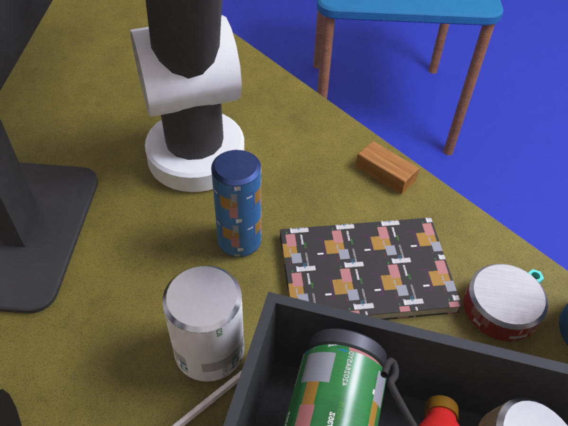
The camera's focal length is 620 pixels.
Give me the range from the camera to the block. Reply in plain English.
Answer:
The block sits 81 centimetres from the camera.
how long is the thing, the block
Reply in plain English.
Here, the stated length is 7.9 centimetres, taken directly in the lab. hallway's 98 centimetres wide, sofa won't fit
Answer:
The longest visible dimension of the block is 7.9 centimetres.
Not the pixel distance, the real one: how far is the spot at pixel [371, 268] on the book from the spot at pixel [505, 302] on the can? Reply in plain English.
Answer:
As the crow flies, the spot at pixel [371, 268] on the book to the spot at pixel [505, 302] on the can is 14.7 centimetres.
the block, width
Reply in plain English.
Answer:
The span of the block from edge to edge is 4 centimetres.
